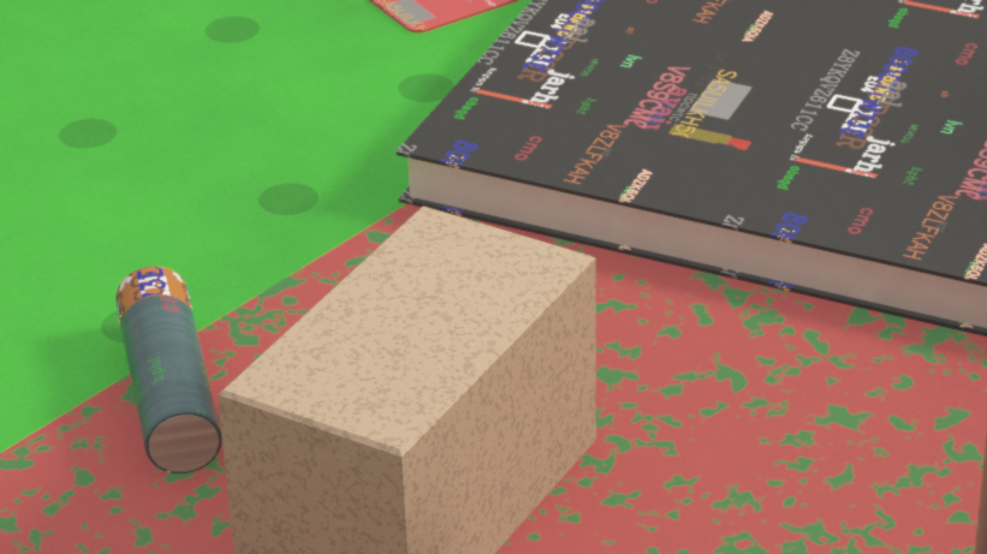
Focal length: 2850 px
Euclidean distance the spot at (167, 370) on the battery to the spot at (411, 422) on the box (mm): 78
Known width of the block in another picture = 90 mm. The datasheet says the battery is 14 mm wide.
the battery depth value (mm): 536
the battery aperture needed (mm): 14
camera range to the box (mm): 475
